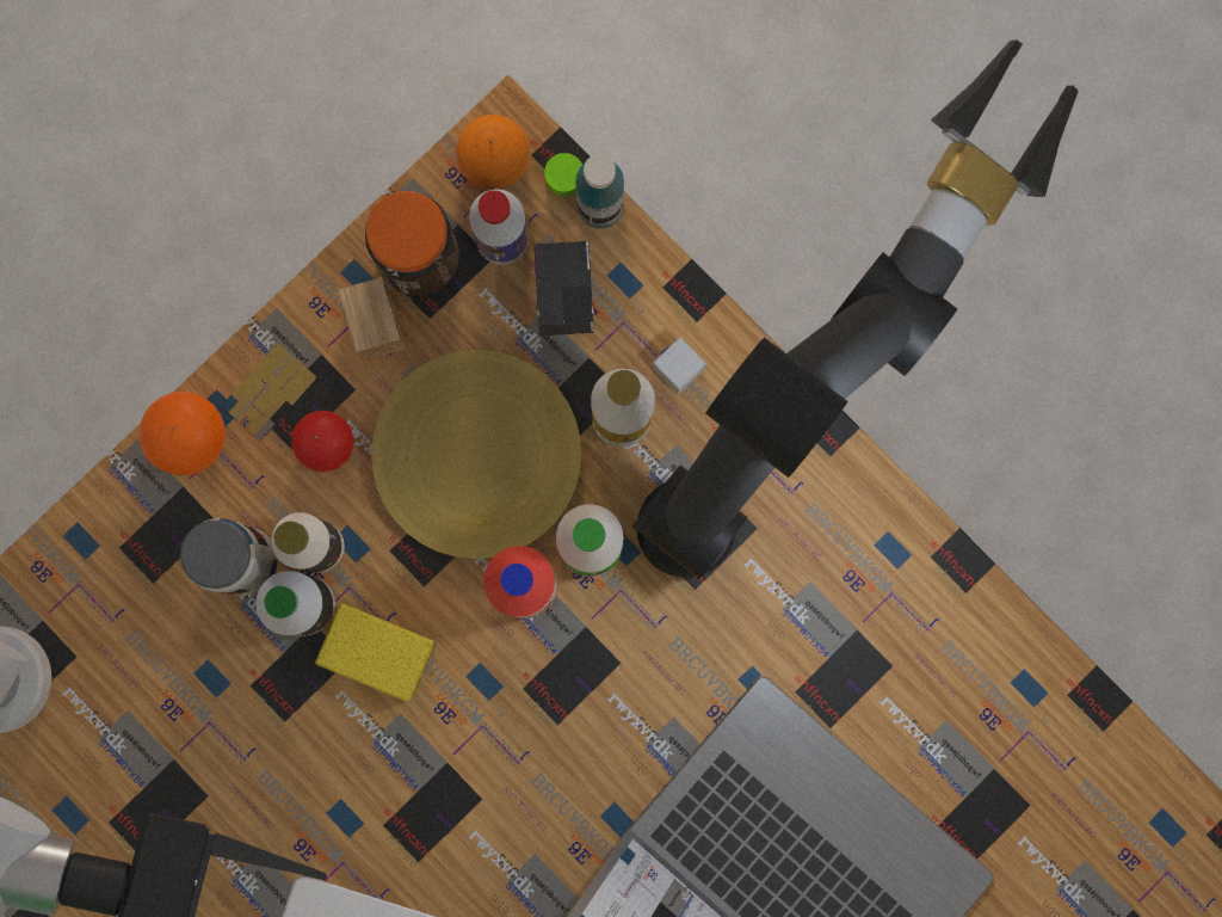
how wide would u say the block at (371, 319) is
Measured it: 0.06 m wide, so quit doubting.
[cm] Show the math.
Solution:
True size ~ 6.0 cm (your figure)
No estimate is needed, so the answer is 6.0 cm.
